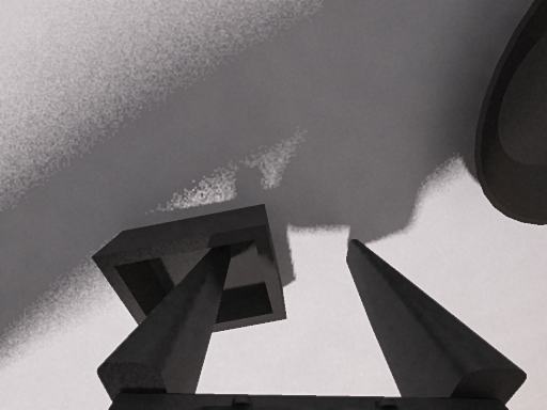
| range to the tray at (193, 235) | 105 mm. |
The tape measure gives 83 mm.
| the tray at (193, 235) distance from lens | 83 mm. |
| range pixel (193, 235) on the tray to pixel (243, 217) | 22 mm. |
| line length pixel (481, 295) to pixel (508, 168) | 96 mm. |
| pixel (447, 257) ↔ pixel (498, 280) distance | 48 mm. |
